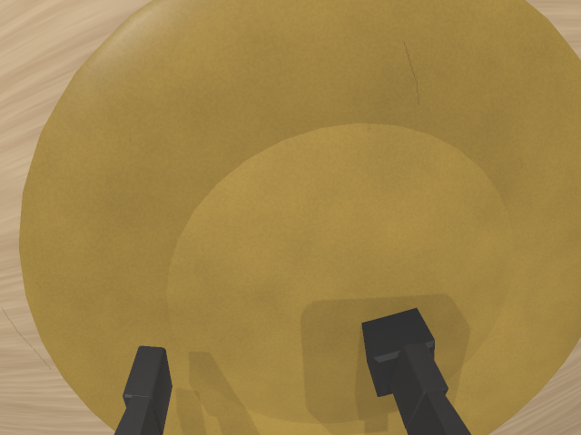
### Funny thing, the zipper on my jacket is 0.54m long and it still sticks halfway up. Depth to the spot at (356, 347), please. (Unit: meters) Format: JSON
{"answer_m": 0.121}

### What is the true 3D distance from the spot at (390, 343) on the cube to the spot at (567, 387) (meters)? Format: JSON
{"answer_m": 0.152}

